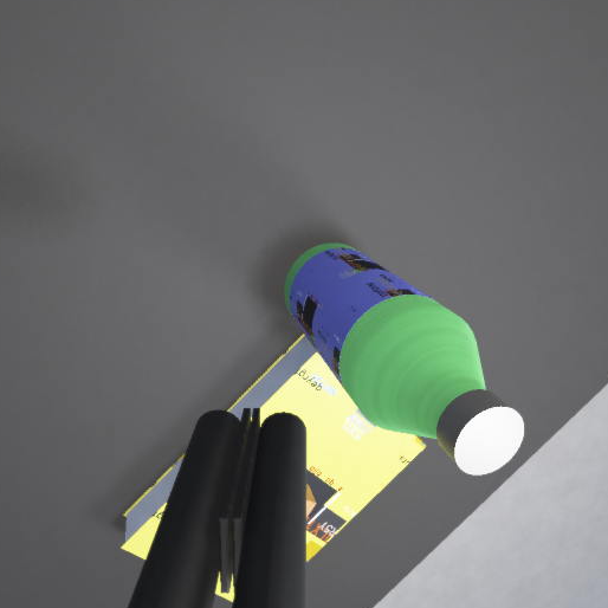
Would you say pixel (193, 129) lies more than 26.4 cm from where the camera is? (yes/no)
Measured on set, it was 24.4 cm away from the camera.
no
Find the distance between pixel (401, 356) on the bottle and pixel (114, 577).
26.4 cm
